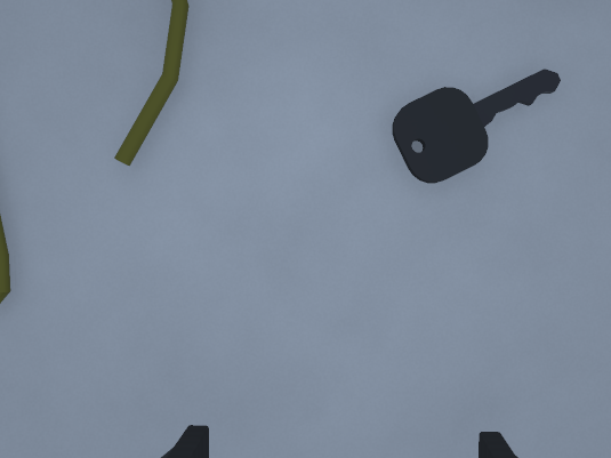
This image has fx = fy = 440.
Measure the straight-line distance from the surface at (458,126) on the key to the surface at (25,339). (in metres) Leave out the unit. 0.14
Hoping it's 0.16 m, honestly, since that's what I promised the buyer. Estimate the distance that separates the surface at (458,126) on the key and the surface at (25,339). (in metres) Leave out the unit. 0.14
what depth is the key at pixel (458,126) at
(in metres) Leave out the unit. 0.126
